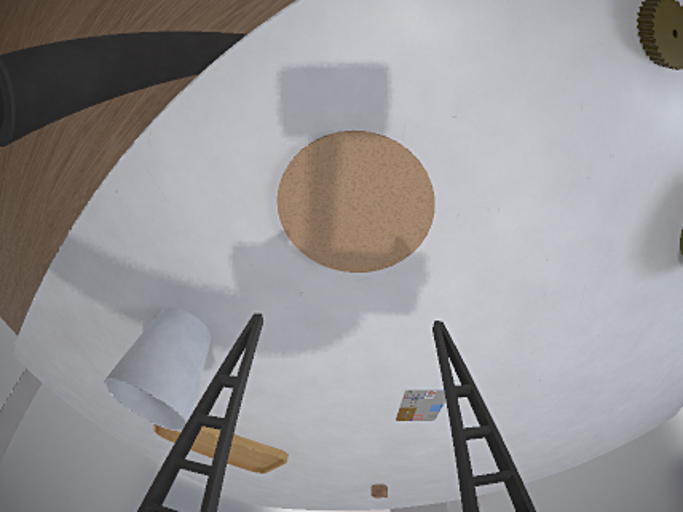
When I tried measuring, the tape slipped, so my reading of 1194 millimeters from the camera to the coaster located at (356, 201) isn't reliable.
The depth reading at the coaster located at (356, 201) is 196 millimeters.
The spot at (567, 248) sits 205 millimeters from the camera.
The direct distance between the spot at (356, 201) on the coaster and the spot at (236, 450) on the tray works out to 586 millimeters.
